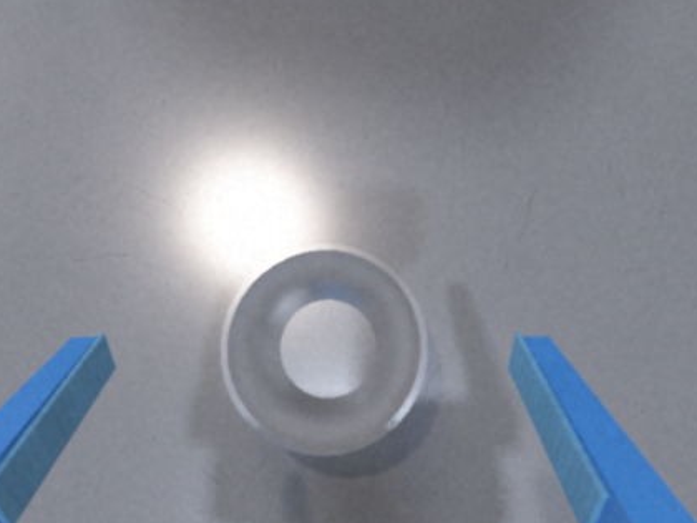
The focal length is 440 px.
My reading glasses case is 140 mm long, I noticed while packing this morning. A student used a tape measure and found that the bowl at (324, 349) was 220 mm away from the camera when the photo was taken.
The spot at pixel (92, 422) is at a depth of 219 mm.
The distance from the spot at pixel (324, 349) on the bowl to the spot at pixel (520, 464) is 104 mm.
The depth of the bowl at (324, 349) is 220 mm.
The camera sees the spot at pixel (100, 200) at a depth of 250 mm.
